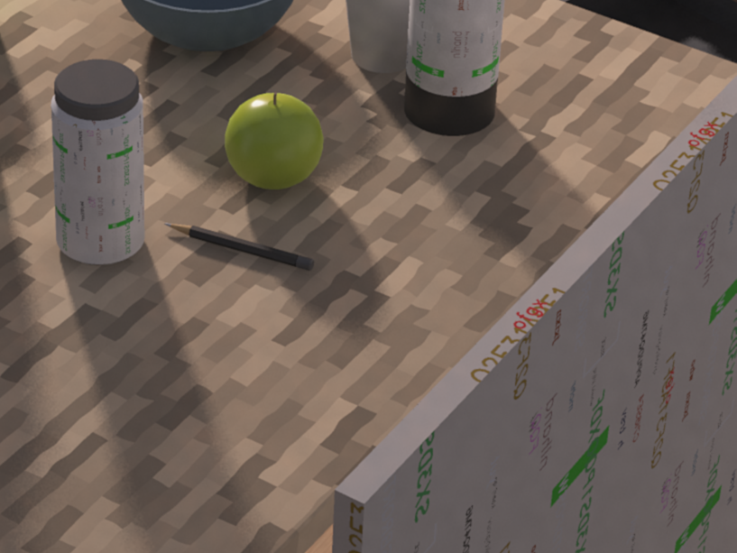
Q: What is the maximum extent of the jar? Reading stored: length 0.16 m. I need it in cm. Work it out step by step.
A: Actual size ≈ 16.0 cm (as stated)
Answer: 16.0 cm
